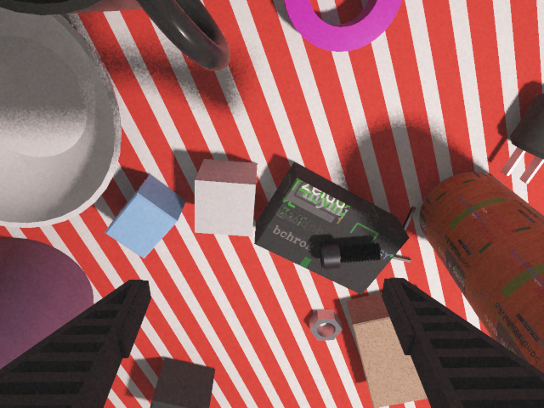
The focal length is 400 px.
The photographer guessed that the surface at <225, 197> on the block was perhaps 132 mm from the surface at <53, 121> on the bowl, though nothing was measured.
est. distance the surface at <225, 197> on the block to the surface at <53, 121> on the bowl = 104 mm.
